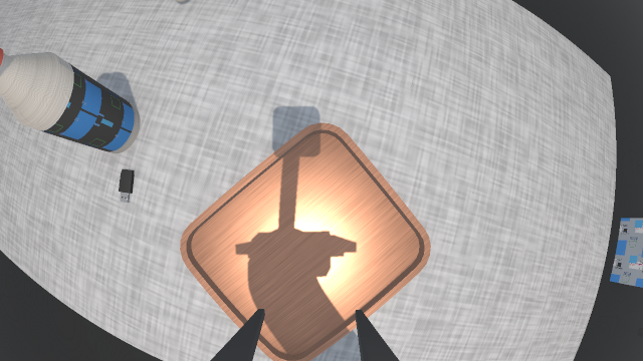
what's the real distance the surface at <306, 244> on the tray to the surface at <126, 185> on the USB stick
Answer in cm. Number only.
23
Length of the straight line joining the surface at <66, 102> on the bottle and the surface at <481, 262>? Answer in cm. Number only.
48.4
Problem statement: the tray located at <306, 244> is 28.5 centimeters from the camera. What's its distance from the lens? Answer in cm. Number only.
28.5
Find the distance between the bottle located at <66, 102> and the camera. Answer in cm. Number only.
16.1
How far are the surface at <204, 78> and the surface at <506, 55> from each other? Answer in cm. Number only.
41.1
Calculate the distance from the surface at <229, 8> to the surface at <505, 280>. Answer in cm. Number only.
49.6
